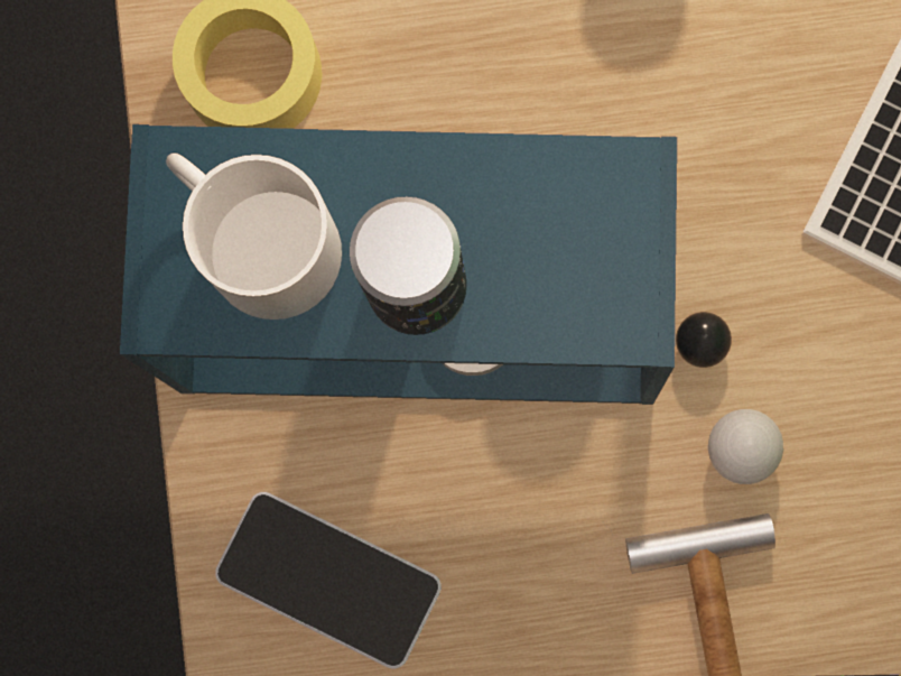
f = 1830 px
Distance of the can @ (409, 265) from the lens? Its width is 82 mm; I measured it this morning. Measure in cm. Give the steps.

Physical span ~ 8.2 cm (your figure)
Edge pixels: (358, 279), (460, 253)
Apparent span = sqrt((460 - 358)**2 + (279 - 253)**2) = 105 px
Distance = focal length * physical span / apparent span = 1830 * 8.2 / 105 = 142.9 cm
